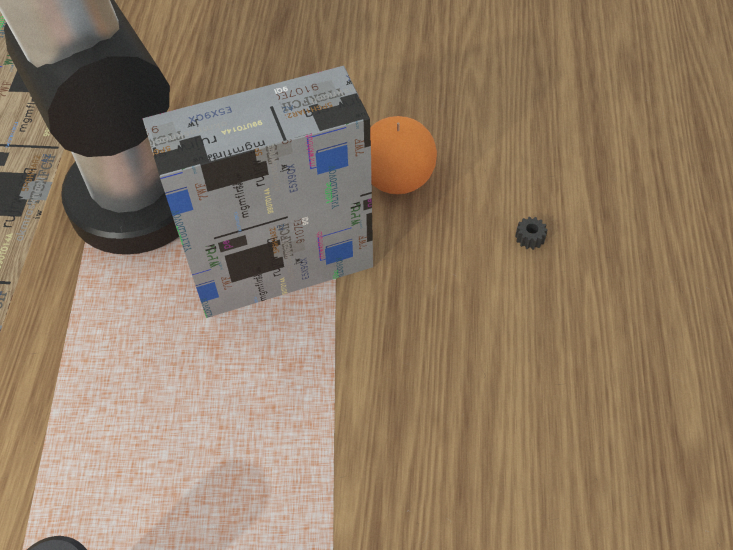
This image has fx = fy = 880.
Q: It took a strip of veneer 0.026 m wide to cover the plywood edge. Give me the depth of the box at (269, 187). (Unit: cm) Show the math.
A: Real size ≈ 16.8 cm
Endpoints: (173, 218), (370, 160)
Size in pixels = sqrt((370 - 173)^2 + (218 - 160)^2) = 205 px
Distance = focal length * real size / size in pixels = 880 * 16.8 / 205 = 72.1 cm
